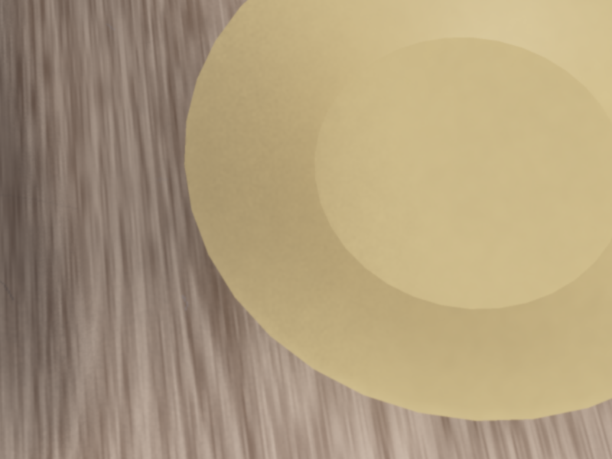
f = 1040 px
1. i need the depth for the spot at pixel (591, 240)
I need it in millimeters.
About 278 mm.
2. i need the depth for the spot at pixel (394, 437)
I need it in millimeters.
About 259 mm.
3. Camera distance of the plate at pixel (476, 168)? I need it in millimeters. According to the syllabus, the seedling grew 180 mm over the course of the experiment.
About 289 mm.
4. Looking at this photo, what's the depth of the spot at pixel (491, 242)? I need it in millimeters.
About 278 mm.
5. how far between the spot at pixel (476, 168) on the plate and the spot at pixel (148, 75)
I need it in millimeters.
About 100 mm.
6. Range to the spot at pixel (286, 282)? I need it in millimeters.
About 264 mm.
